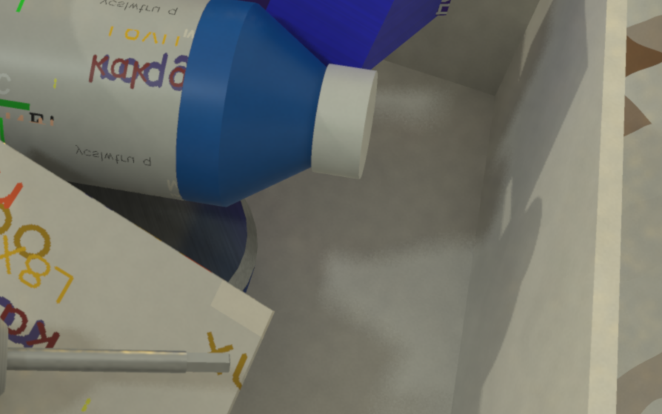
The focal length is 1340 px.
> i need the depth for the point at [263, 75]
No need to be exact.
roughly 35 centimetres
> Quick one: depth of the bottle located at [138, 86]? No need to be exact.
roughly 34 centimetres
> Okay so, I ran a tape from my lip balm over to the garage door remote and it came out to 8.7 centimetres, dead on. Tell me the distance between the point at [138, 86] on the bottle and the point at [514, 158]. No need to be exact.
roughly 15 centimetres
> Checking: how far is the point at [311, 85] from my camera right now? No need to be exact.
roughly 36 centimetres
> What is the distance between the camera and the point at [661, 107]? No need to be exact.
roughly 55 centimetres
